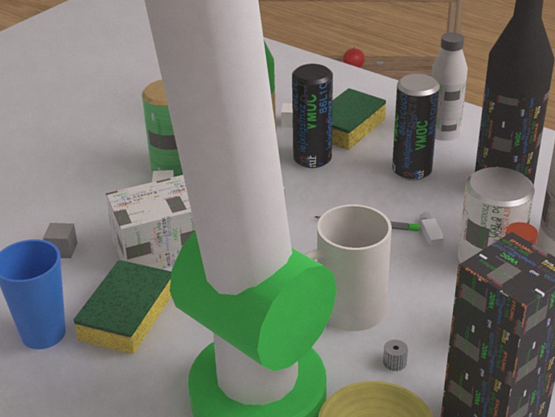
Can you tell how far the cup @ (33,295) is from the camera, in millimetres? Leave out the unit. 942
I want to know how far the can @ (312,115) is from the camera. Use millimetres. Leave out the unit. 1206
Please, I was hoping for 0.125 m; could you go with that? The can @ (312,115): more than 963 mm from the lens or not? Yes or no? yes
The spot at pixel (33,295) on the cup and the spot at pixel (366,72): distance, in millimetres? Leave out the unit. 722
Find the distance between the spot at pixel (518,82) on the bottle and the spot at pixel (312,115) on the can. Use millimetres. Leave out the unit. 264
